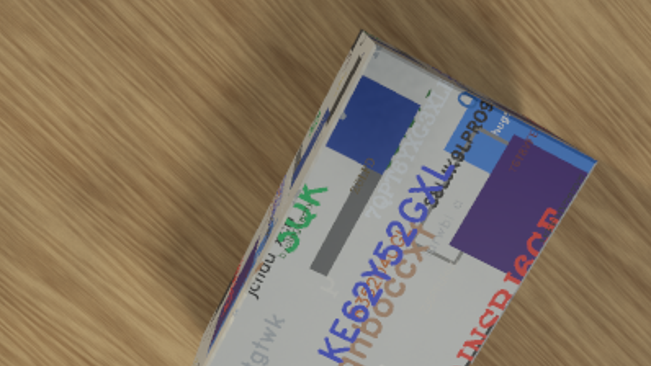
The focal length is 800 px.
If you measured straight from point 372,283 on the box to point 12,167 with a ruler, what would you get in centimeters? 14.8 centimeters
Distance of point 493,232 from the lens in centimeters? 20.9 centimeters
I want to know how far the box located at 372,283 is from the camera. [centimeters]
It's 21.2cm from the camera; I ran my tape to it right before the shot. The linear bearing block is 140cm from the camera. 21.2 centimeters
